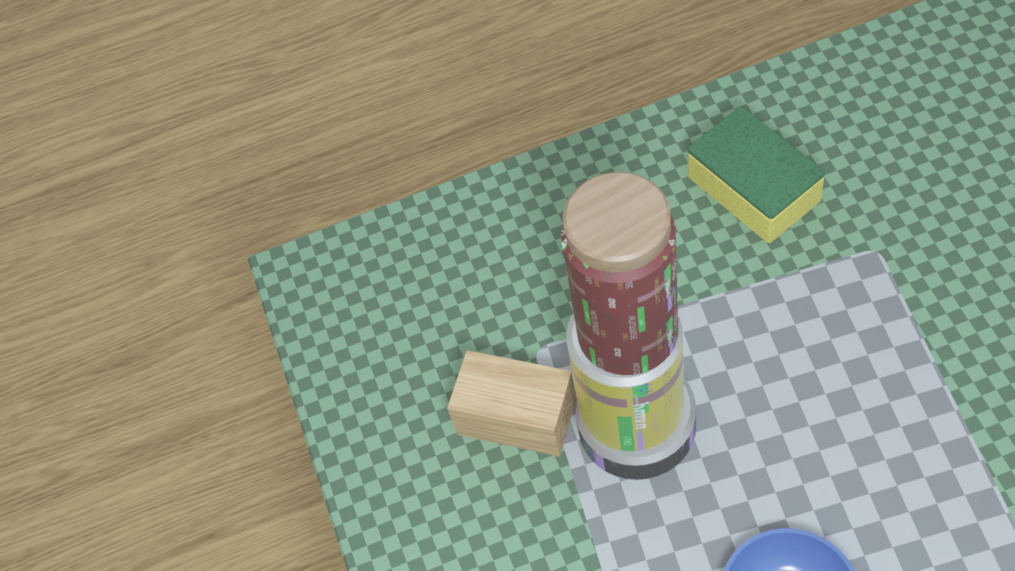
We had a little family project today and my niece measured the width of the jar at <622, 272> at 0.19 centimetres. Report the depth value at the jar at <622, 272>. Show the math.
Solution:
0.19 centimetres can't be right, so I'll go by the picture.
Real size ~ 6.2 cm
Opposite edges: (567, 275), (676, 272)
Size in the image = sqrt((676 - 567)**2 + (275 - 272)**2) = 109 px
Focal length ~ 1330 px
Distance = focal length * real size / size in the image = 1330 * 6.2 / 109 = 75.7 cm
